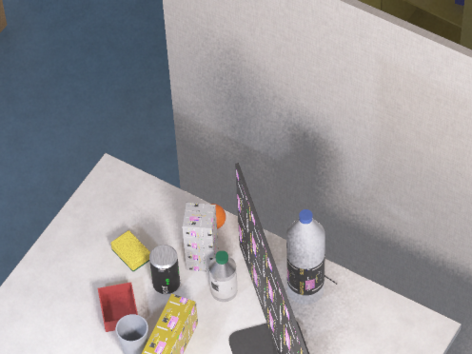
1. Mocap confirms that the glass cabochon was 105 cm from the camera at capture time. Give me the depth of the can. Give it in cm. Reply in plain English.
The depth of the can is 436cm.
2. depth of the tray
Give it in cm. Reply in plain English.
The tray sits 443cm from the camera.
